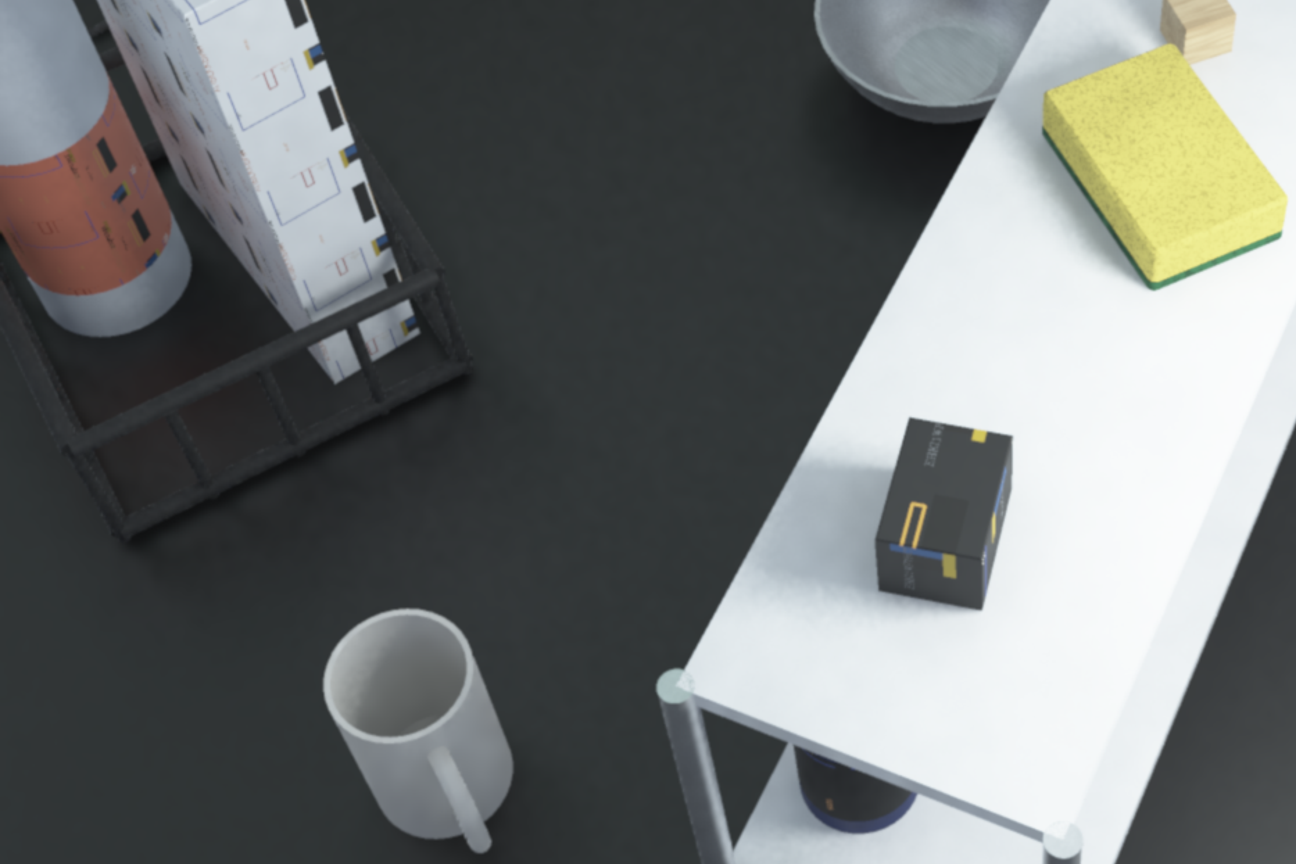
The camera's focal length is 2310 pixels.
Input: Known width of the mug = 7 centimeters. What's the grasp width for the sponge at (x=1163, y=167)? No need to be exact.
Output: 8 centimeters wide.
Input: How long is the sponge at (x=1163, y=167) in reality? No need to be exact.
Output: 12 centimeters end to end.
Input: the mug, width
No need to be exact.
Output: From what you told me, 7 centimeters.
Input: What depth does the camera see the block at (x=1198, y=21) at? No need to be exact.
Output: 117 centimeters.
